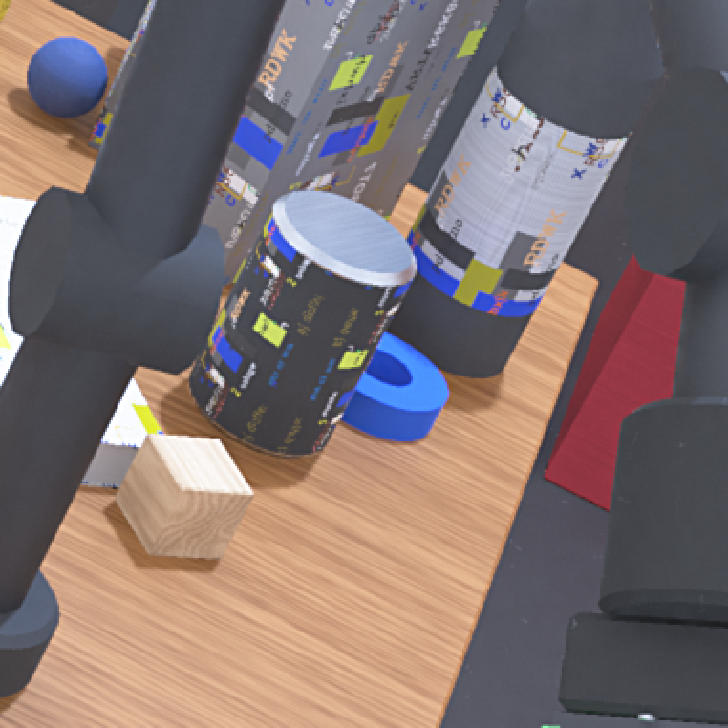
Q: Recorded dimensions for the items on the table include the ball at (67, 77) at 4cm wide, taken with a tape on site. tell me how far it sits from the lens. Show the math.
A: Real span ≈ 4.0 cm (as stated)
Opposite edges: (27, 77), (106, 77)
Span in the image = 106 - 27 = 79 px
Focal length ≈ 4080 px
Depth = focal length × real span / span in the image = 4080 × 4.0 / 79 = 206.6 cm
